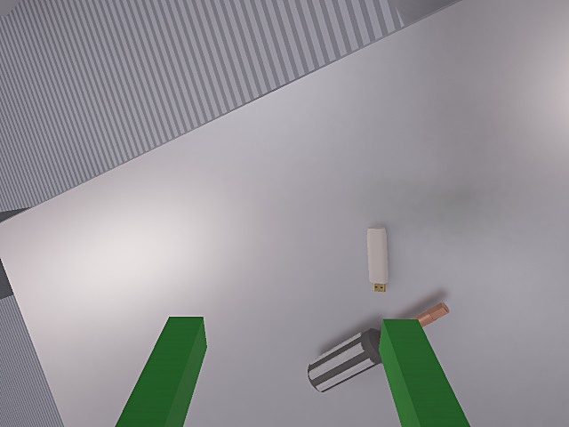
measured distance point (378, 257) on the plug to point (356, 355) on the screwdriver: 69 mm.
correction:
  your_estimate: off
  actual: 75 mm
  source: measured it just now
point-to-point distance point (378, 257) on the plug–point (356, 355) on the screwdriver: 75 mm.
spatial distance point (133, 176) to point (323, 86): 218 mm.
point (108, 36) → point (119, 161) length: 583 mm.
